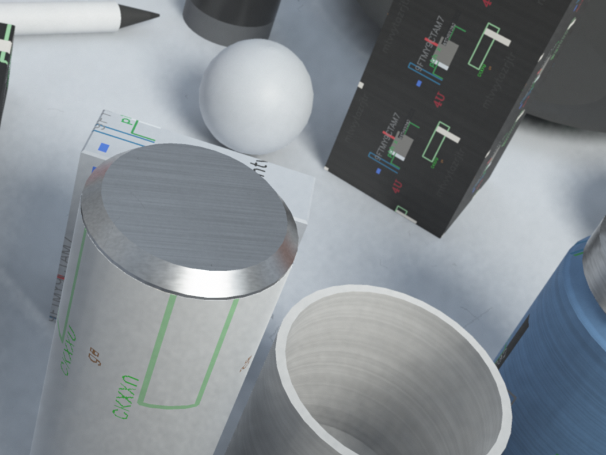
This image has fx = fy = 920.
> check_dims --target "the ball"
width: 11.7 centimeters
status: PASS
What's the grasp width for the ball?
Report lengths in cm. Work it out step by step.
True size: about 11.7 cm (as stated)
No estimate is needed, so the answer is 11.7 cm.
